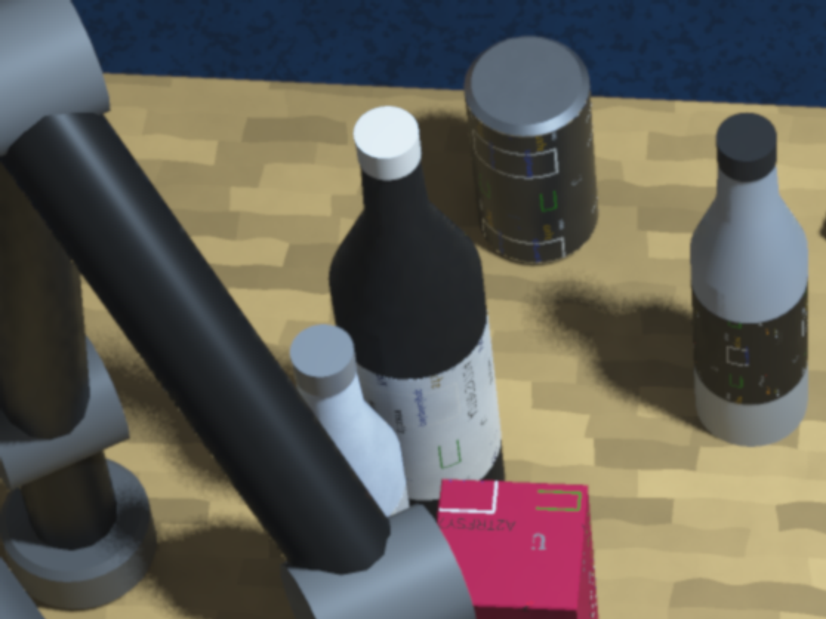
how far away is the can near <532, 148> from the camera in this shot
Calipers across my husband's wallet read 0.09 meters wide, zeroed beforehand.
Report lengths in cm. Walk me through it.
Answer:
Physical size ≈ 6.4 cm
Edge pixels: (472, 154), (593, 145)
Size in the image = √((593 - 472)² + (154 - 145)²) = 121 px
Focal length ≈ 4310 px
Distance = focal length · physical size / size in the image = 4310 · 6.4 / 121 = 228.0 cm
